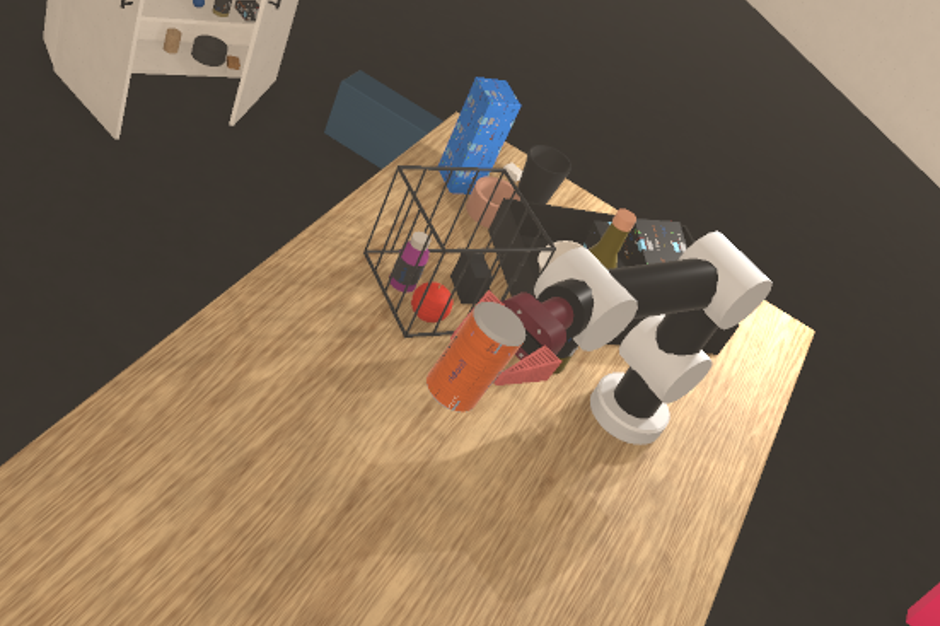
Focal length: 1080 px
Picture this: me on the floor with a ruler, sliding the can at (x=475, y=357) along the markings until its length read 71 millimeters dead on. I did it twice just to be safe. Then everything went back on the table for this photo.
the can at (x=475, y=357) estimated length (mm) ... 71
